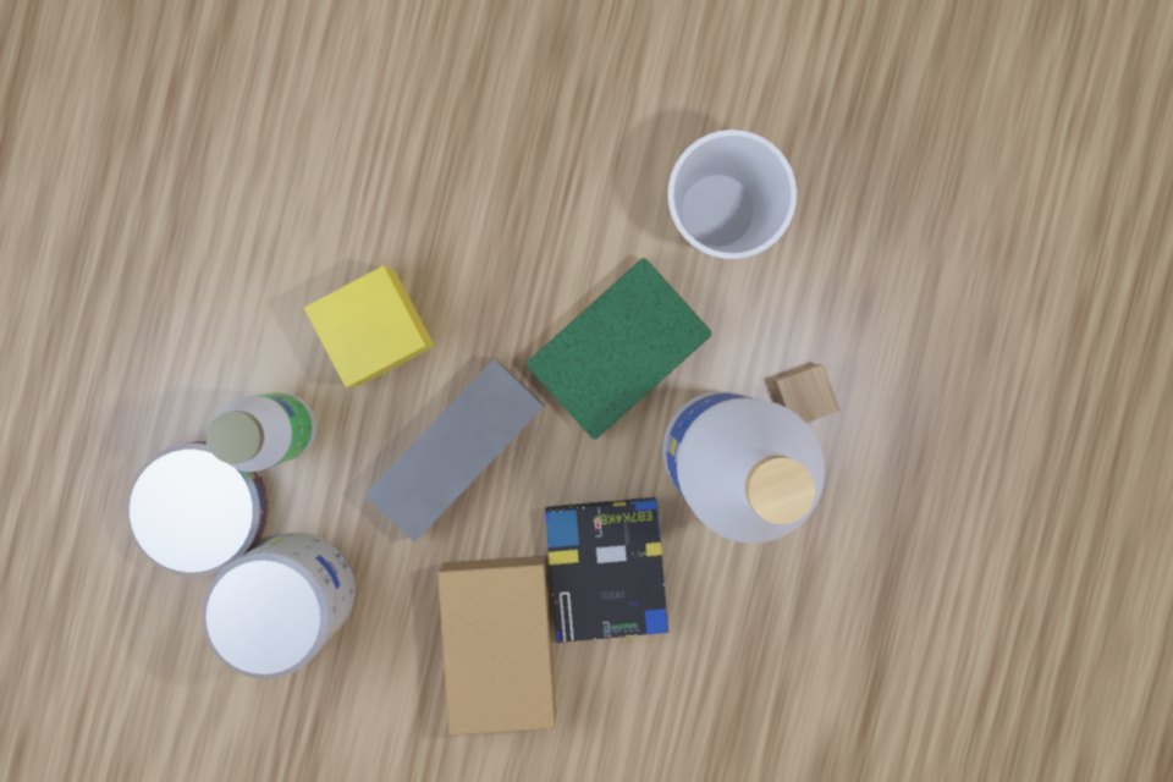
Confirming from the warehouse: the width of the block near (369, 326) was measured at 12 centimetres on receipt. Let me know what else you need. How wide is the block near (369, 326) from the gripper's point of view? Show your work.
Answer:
Actual span = 12.0 cm (given)
Answer: 12.0 cm
